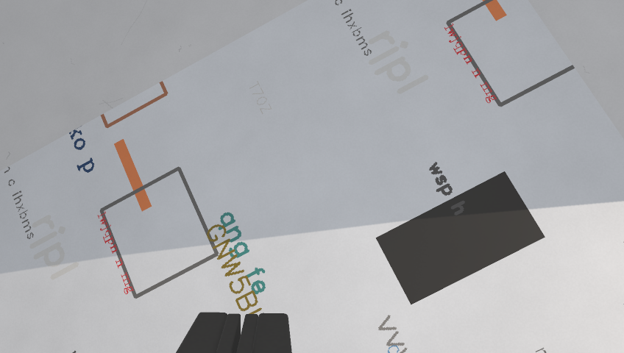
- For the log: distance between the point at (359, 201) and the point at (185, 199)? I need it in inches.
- approx. 3.3 in
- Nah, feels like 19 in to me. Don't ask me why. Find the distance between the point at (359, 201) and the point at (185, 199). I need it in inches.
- approx. 3.3 in
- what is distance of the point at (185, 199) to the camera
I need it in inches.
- approx. 9.5 in
